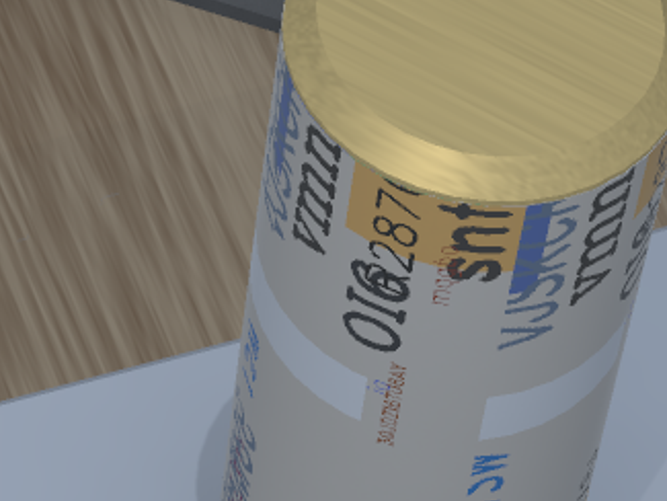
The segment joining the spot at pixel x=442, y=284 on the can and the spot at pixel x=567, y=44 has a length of 0.035m.
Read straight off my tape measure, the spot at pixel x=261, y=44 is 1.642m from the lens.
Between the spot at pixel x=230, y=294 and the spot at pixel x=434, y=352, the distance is 0.961m.
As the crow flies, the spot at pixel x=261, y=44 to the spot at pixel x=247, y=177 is 0.059m.
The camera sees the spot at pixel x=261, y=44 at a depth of 1.642m.
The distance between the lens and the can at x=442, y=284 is 0.605m.
